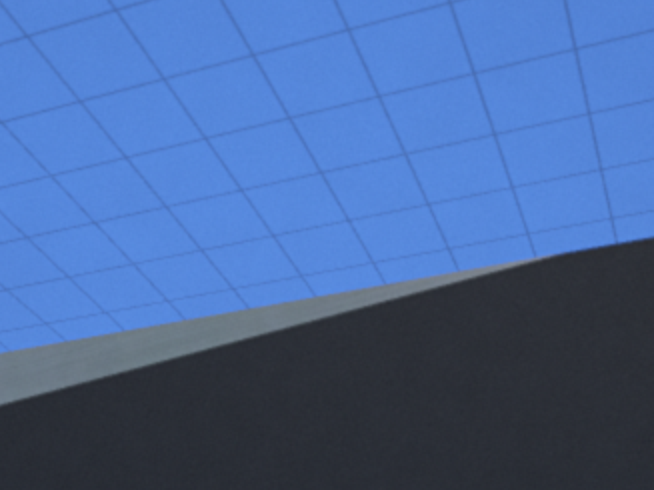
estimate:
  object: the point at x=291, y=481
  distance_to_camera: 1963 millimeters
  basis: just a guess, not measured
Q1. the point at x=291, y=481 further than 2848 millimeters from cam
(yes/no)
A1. no

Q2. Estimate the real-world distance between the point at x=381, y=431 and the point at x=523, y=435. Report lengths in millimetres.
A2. 293 millimeters

